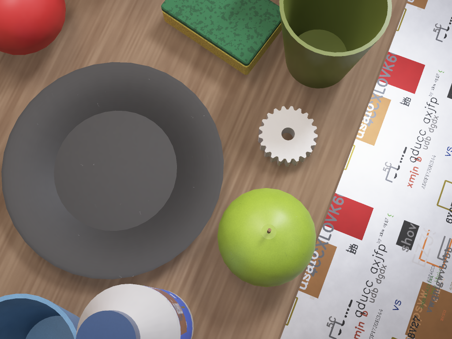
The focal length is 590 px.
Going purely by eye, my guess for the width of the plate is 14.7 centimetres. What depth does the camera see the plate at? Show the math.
Actual size ≈ 18.2 cm
Opposite edges: (6, 206), (218, 135)
Apparent size = sqrt((218 - 6)^2 + (206 - 135)^2) = 224 px
Distance from the camera = focal length * actual size / apparent size = 590 * 18.2 / 224 = 47.9 cm
